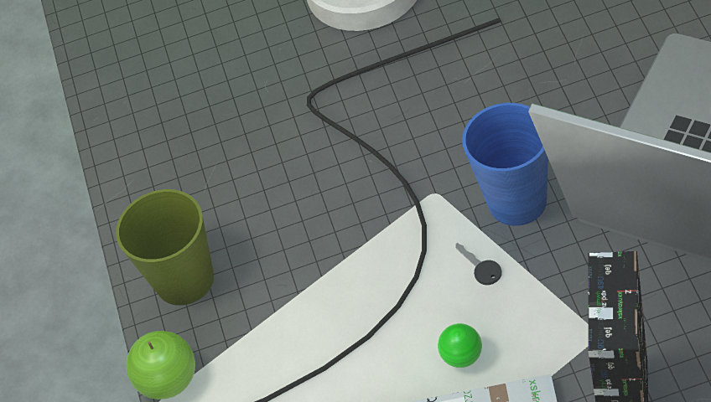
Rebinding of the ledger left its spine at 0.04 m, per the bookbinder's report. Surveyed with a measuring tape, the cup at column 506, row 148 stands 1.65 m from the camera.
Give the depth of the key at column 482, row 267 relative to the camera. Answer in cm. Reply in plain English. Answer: It's 163 centimetres away.
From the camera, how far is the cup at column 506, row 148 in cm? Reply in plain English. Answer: 165 centimetres from the camera.
